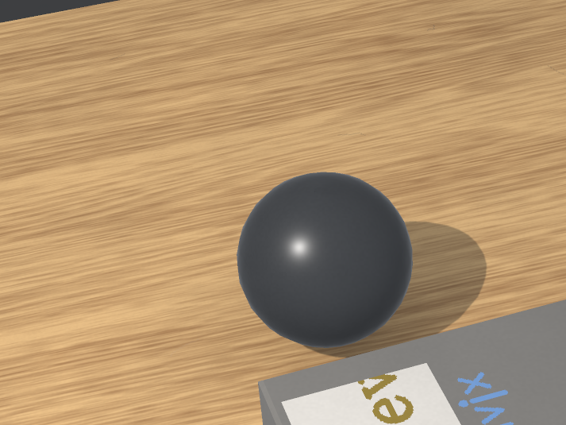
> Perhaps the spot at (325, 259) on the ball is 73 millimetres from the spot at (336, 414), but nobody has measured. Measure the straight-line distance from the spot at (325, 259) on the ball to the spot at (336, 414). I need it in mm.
98 millimetres
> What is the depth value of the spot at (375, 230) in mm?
374 millimetres
